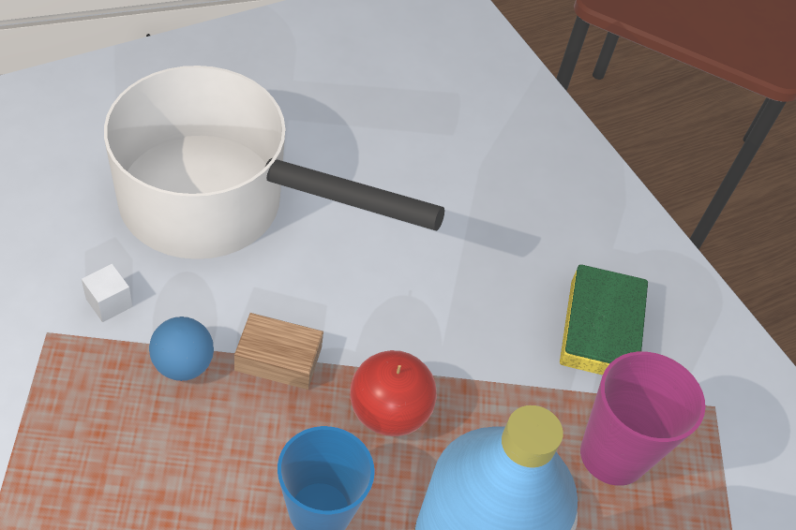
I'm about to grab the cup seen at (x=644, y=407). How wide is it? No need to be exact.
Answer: 8 cm
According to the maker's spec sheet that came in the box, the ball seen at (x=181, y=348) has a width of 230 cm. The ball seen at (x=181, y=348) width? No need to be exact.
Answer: 230 cm can't be right. It looks like about 5 cm.
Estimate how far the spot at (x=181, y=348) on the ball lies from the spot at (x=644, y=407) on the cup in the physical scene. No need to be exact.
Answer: 40 cm
